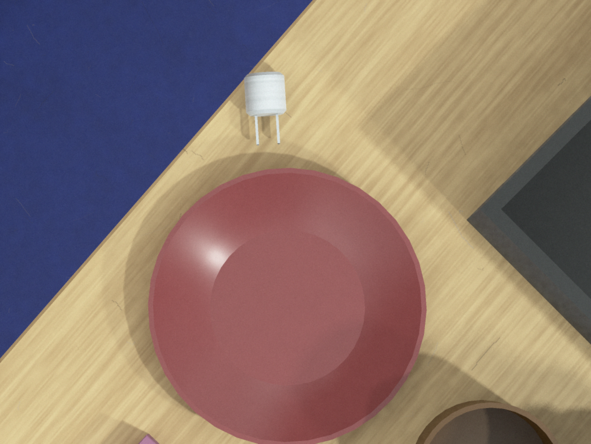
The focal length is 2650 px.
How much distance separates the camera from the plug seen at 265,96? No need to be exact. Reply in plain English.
About 1.6 metres.
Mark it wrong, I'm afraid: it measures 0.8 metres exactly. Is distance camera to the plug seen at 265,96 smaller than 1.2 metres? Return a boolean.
true
